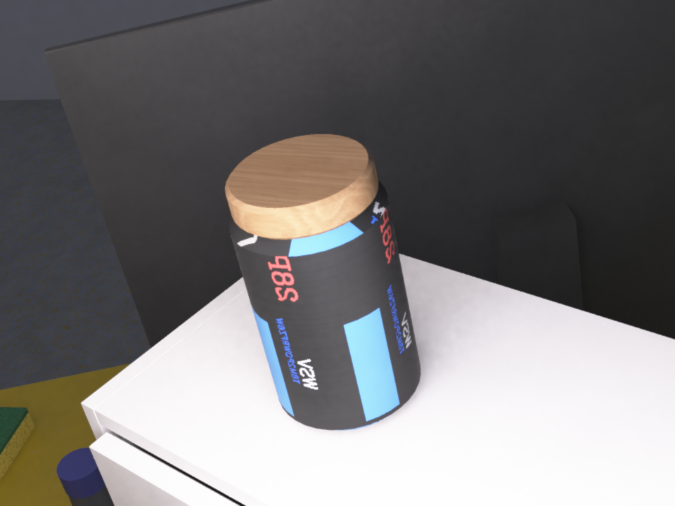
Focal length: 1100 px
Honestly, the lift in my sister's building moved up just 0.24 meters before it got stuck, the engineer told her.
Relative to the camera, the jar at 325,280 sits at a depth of 0.444 meters.
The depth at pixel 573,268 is 0.79 meters.
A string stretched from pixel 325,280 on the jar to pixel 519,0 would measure 0.335 meters.
